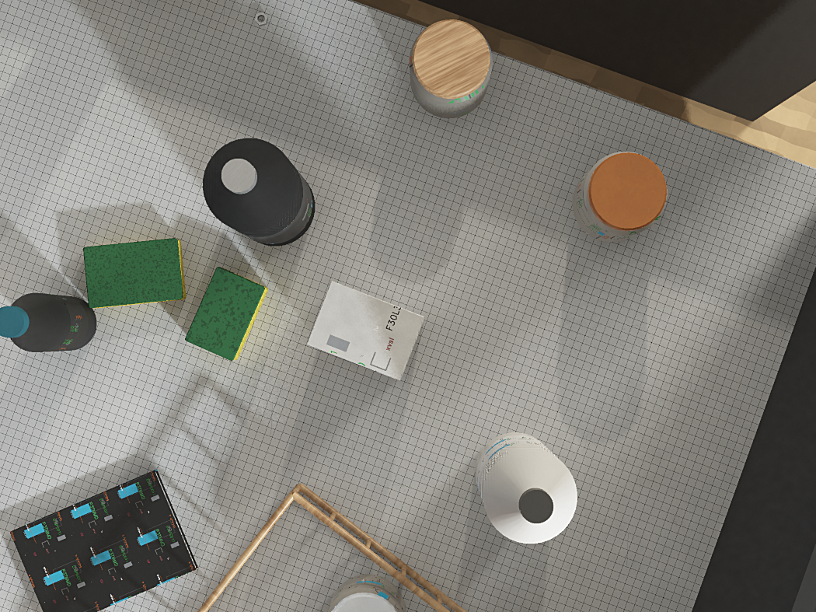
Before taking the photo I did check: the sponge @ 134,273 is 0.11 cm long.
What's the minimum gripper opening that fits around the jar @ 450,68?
0.08 metres
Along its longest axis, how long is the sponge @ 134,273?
I think there's been a mix-up: it looks like 0.11 metres, not 0.11 cm.
